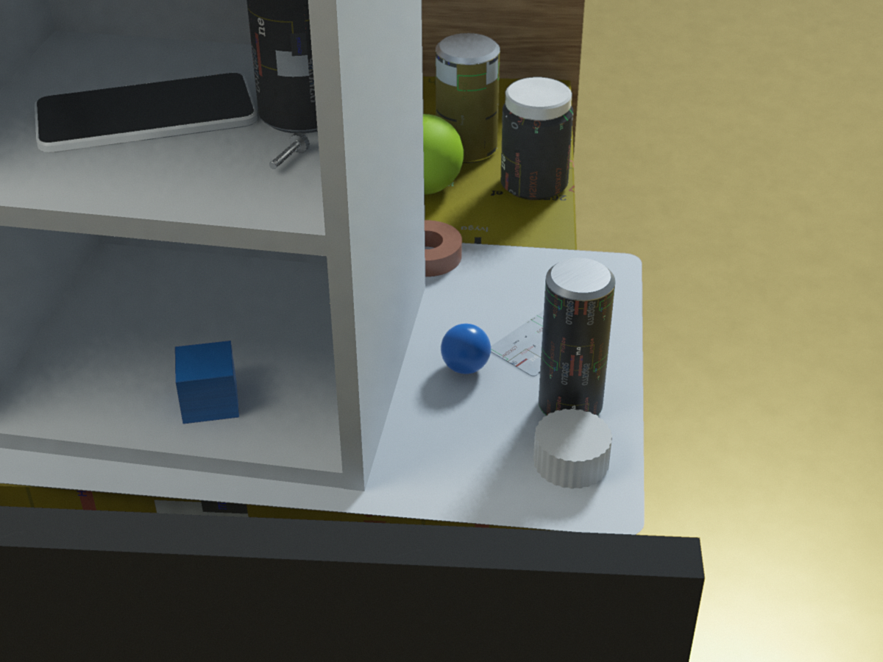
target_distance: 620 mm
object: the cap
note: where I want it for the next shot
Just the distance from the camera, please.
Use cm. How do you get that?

Physical size ≈ 5.7 cm
Edge pixels: (534, 445), (610, 452)
Apparent size = √((610 - 534)² + (452 - 445)²) = 76 px
Focal length ≈ 1260 px
Depth = focal length · physical size / apparent size = 1260 · 5.7 / 76 = 94.5 cm
